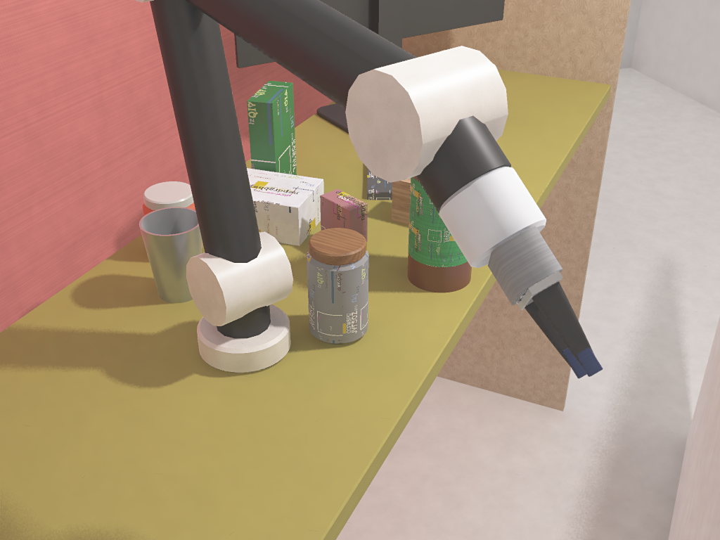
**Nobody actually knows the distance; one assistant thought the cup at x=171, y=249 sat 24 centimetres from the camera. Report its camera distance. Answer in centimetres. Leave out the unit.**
105.4

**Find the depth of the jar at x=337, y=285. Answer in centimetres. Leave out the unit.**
97.7

